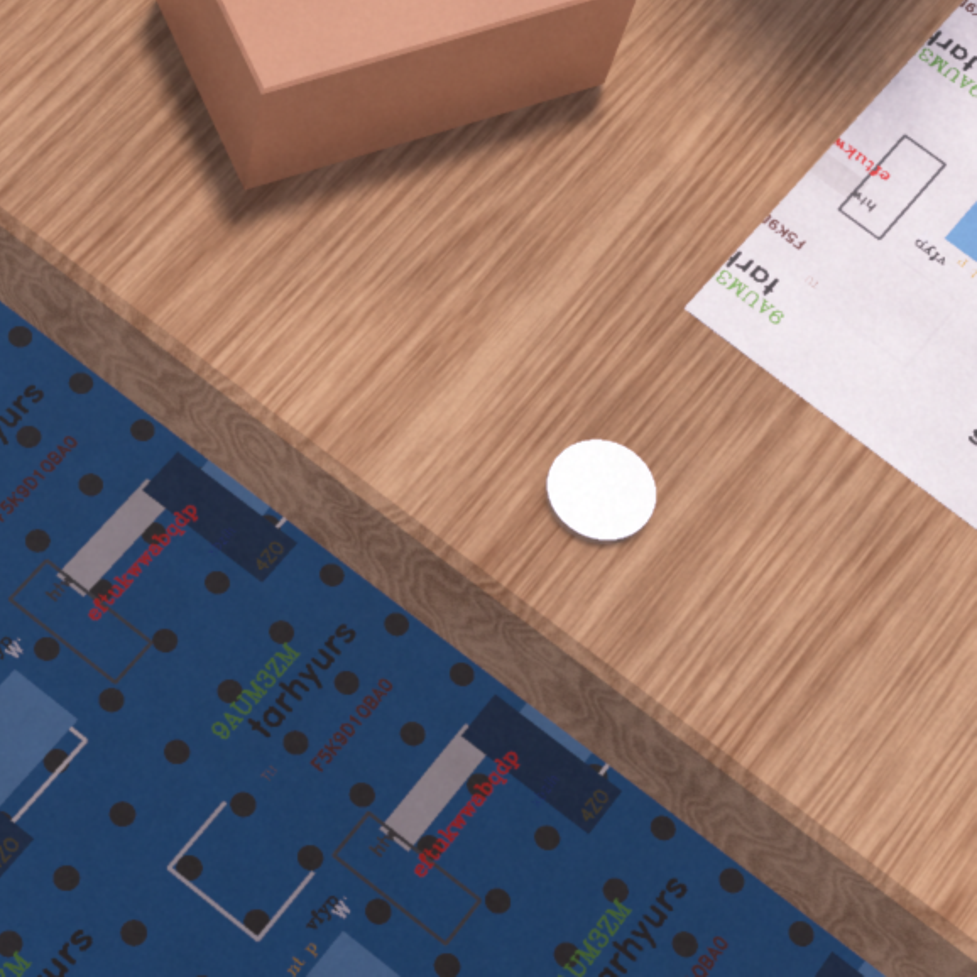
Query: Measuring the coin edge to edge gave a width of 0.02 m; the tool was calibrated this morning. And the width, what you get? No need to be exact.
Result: 0.02 m
